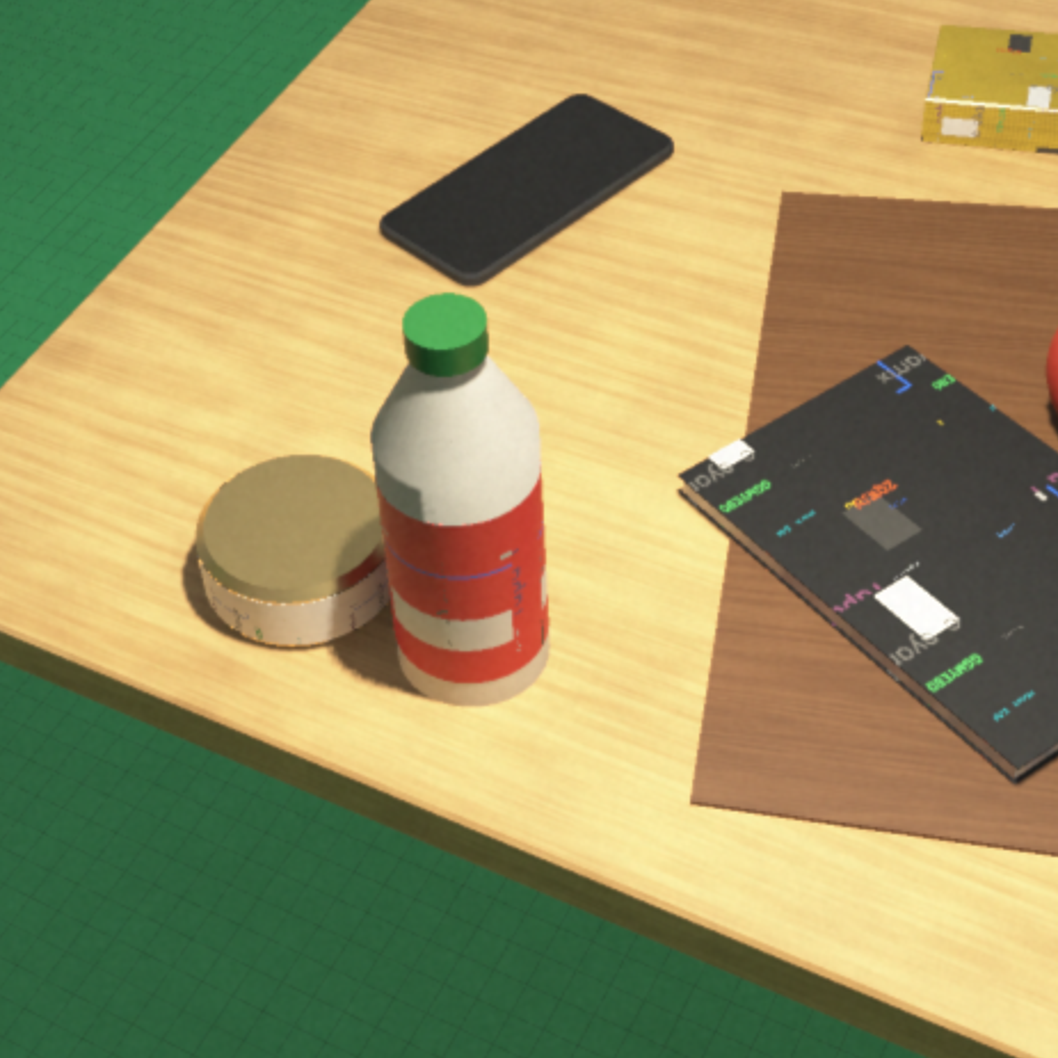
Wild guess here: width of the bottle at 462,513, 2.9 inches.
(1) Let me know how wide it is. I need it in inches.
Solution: 2.3 inches
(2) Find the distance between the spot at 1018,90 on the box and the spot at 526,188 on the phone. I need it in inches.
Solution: 9.7 inches
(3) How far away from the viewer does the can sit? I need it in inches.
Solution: 33.1 inches
